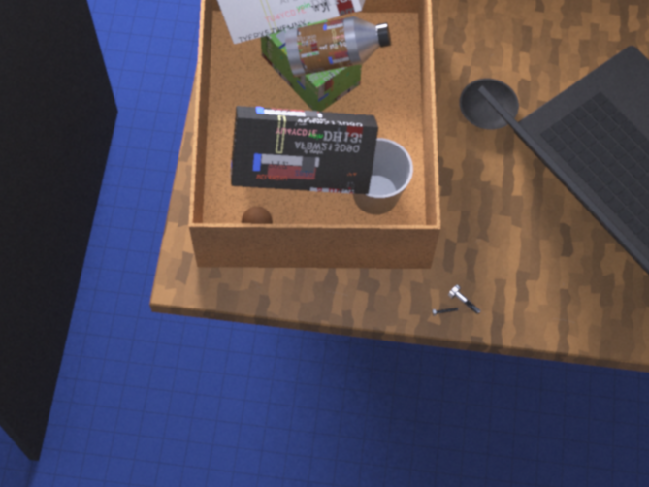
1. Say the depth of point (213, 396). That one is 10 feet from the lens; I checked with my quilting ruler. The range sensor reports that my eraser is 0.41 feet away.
The depth at point (213, 396) is 10 feet.
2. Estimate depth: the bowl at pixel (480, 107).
The camera is separated from the bowl at pixel (480, 107) by 7 feet.
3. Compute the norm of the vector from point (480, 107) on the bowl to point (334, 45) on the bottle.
The distance from point (480, 107) on the bowl to point (334, 45) on the bottle is 1 foot.
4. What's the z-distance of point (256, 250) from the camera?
Seen from the camera, point (256, 250) lies at a depth of 6 feet.
